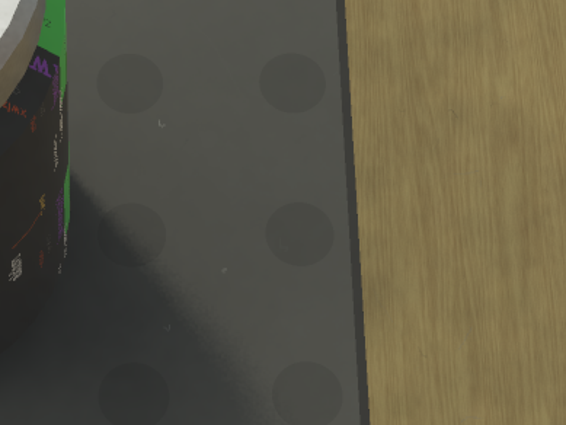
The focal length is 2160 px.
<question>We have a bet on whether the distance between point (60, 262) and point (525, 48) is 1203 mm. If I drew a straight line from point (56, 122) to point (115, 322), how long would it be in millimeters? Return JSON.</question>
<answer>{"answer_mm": 69}</answer>
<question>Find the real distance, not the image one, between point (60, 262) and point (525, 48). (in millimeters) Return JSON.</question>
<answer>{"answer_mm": 1070}</answer>
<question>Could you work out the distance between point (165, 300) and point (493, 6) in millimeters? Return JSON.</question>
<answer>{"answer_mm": 1069}</answer>
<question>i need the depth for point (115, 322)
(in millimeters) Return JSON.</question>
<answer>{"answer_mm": 385}</answer>
